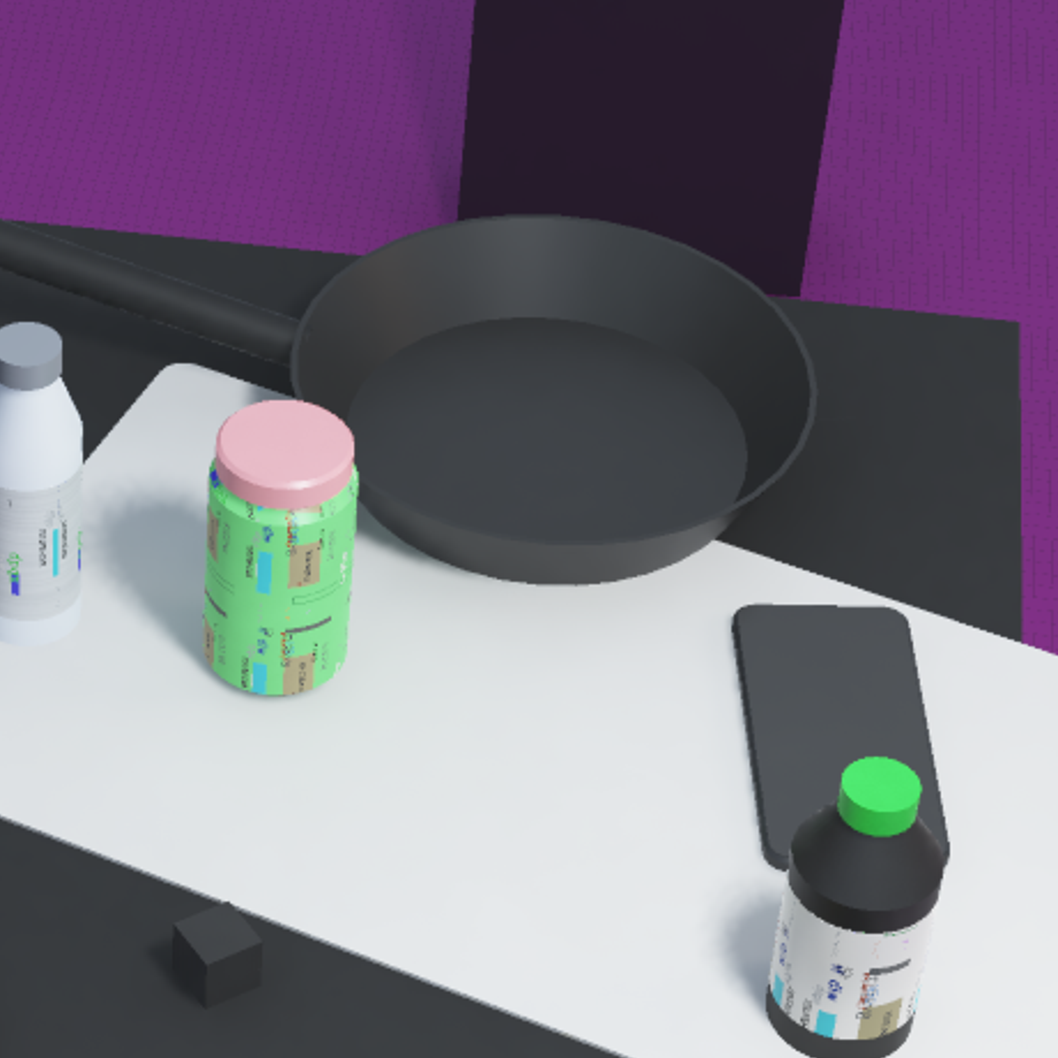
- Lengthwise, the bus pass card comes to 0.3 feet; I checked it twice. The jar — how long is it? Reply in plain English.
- I'd put the jar at 0.4 feet.
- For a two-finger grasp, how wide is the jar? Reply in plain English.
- I'd estimate 0.2 feet.
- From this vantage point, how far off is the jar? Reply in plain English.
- About 5.8 feet from the camera.
